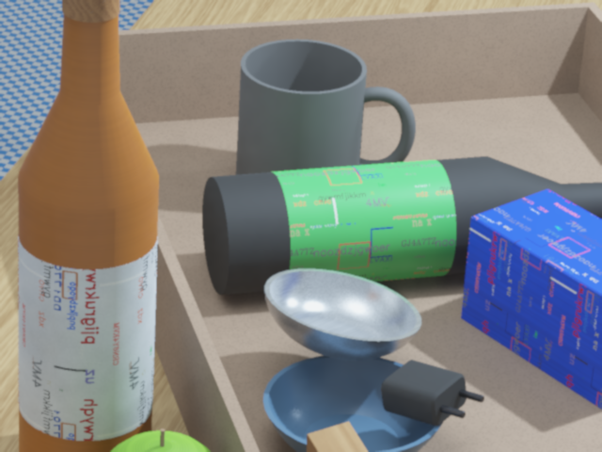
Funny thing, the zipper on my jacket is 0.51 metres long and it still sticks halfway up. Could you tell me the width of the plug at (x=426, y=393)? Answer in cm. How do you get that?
Distance ≈ 139.9 cm
Endpoints: (383, 380), (463, 404)
Size in the image = √((463 - 383)² + (404 - 380)²) = 84 px
Focal length ≈ 2420 px
Actual size = distance · size in the image / focal length = 139.9 · 84 / 2420 = 4.9 cm
